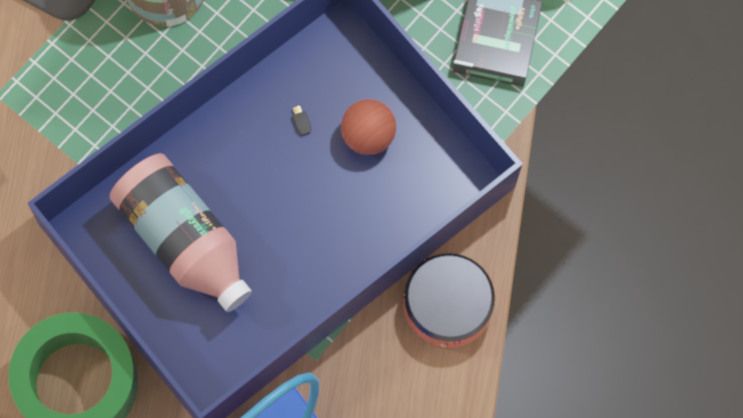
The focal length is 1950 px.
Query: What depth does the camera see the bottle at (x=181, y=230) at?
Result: 1.8 m
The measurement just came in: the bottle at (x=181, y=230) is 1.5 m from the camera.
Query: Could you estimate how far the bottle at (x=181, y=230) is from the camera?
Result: 1.5 m
